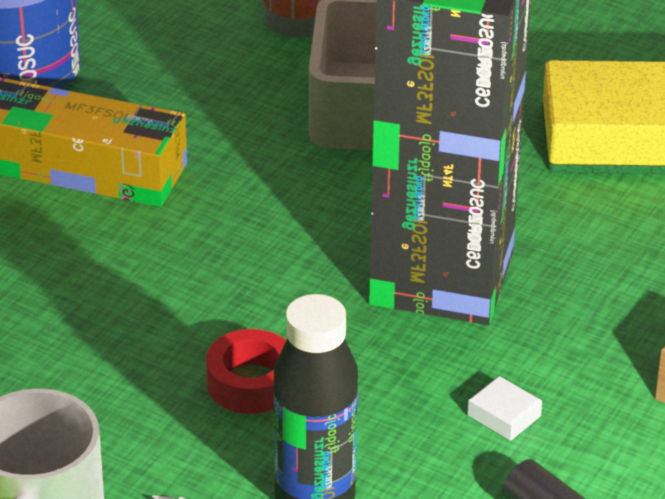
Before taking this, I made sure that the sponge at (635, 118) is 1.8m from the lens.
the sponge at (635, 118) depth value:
1.8m
